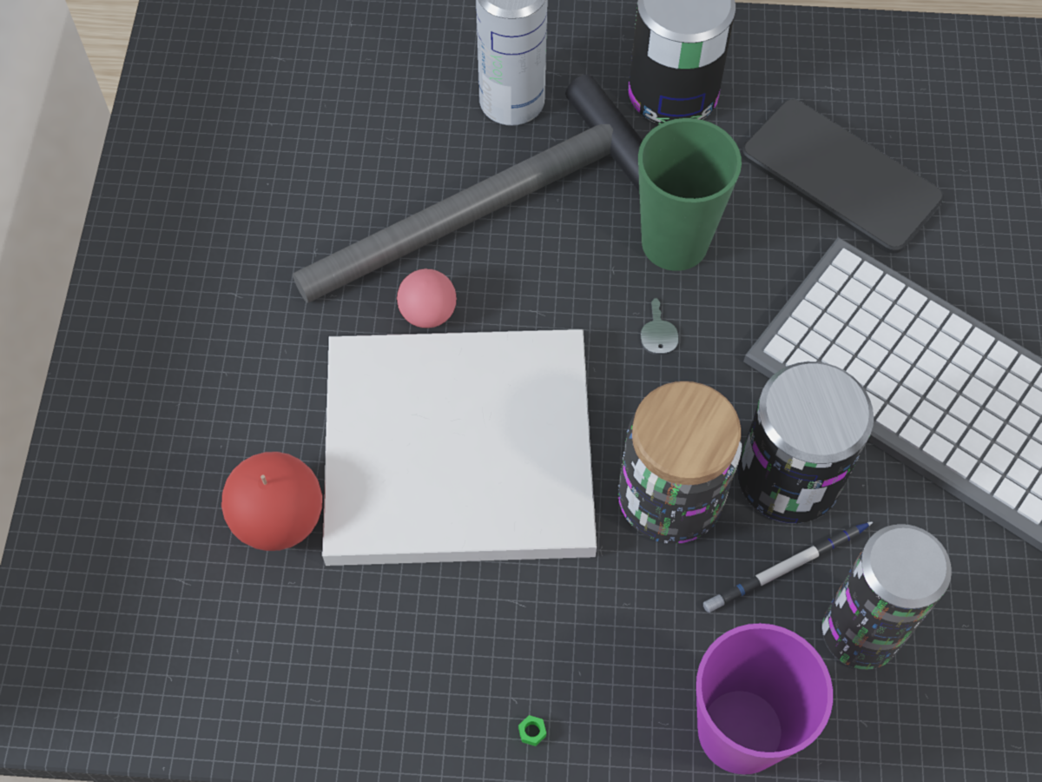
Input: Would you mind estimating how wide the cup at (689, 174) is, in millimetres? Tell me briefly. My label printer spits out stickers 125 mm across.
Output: Just about 64 mm.
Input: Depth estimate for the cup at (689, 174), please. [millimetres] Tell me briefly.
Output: Maybe 1082 mm.
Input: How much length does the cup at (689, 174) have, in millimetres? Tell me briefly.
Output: around 117 mm
